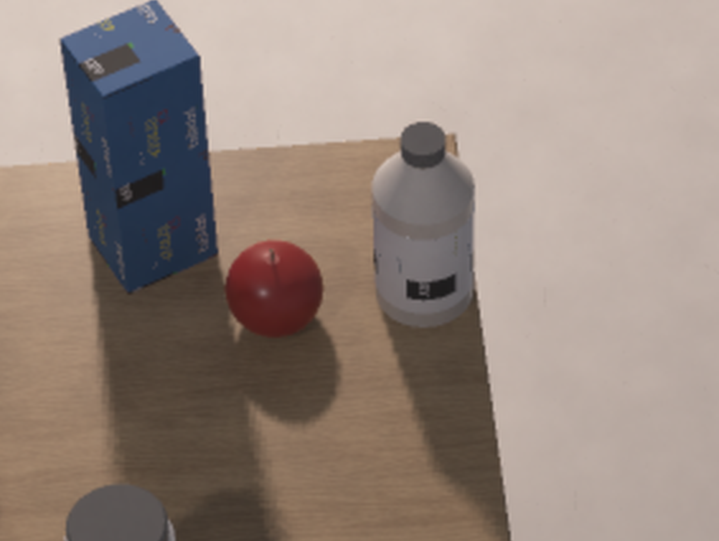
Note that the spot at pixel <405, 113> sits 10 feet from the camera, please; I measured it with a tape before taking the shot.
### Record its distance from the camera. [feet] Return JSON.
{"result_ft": 10}

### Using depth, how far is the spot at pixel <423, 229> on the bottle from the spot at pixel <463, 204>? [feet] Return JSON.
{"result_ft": 0.1}

